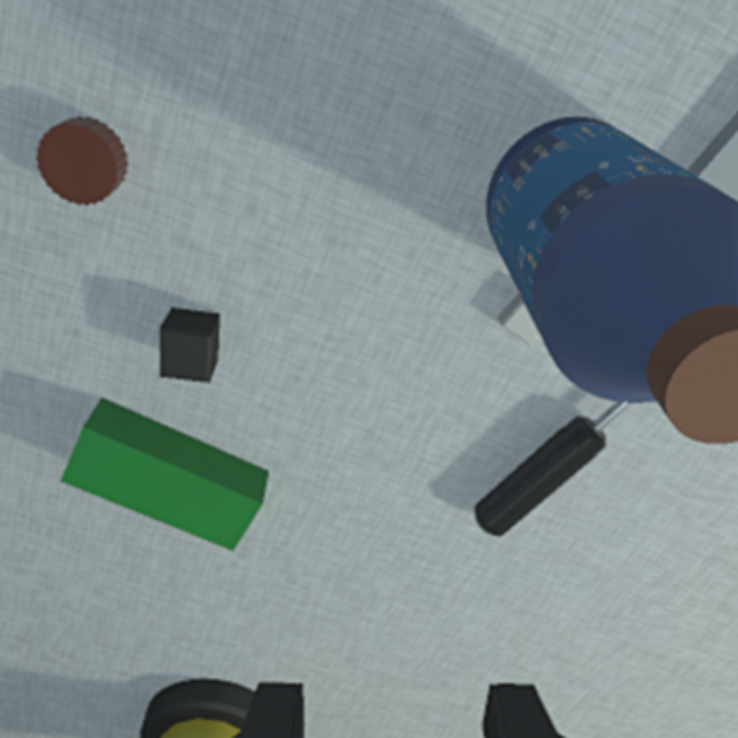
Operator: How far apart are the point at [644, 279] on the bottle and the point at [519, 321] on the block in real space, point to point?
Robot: 13.4 cm
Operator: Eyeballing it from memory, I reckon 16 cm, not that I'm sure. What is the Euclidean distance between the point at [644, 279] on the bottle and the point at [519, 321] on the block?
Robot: 13.4 cm
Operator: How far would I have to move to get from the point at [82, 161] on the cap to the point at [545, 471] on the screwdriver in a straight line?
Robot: 24.3 cm
